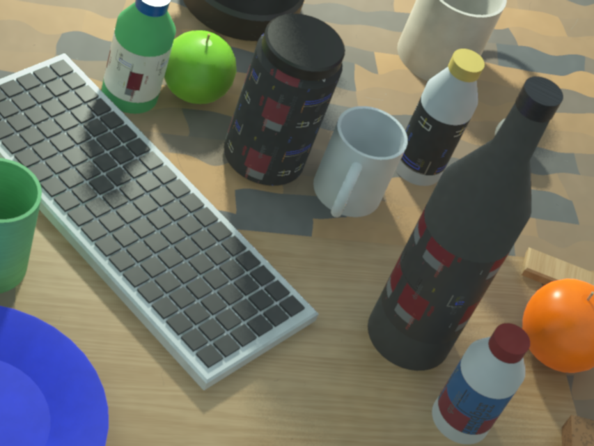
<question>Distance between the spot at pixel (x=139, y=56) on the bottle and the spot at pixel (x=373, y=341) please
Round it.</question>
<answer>About 33 centimeters, straight-line.</answer>
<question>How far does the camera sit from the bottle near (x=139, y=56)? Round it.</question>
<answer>Its depth is about 125 centimeters.</answer>
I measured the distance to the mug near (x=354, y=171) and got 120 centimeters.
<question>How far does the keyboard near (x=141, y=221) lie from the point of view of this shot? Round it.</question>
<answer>Depth: 117 centimeters.</answer>
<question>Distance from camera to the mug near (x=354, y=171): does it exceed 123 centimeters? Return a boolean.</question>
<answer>False</answer>
